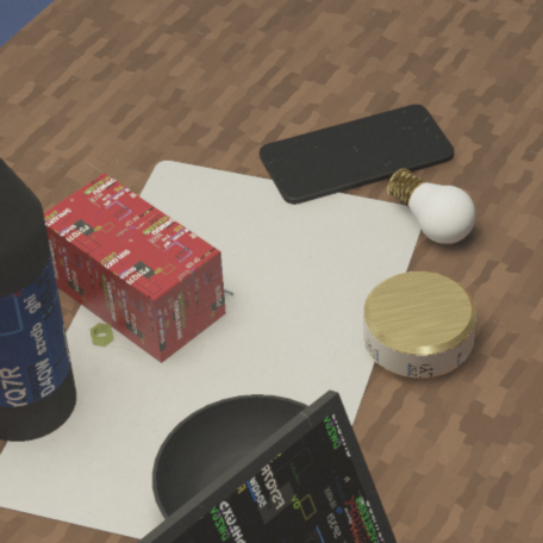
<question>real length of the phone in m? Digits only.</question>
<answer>0.16</answer>
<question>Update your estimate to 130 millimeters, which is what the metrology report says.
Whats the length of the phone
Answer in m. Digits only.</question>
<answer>0.13</answer>
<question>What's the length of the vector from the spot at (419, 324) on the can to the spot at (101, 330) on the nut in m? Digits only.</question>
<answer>0.2</answer>
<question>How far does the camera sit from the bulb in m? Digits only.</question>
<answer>1.07</answer>
